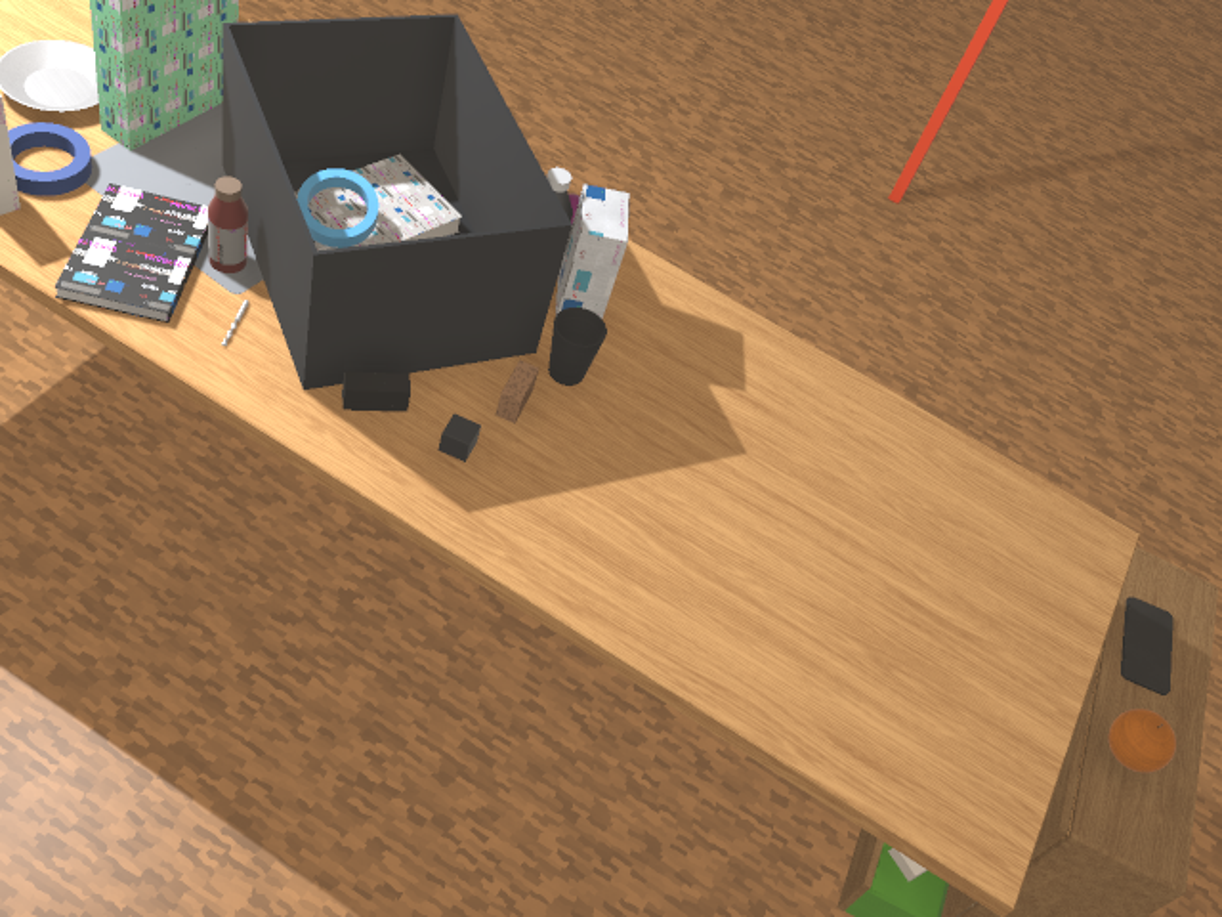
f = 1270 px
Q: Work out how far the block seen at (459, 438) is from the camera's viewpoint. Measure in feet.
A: Looks like 4.8 feet.
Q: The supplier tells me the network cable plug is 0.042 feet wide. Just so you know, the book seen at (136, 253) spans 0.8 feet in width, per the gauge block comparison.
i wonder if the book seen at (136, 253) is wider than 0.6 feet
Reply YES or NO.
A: YES
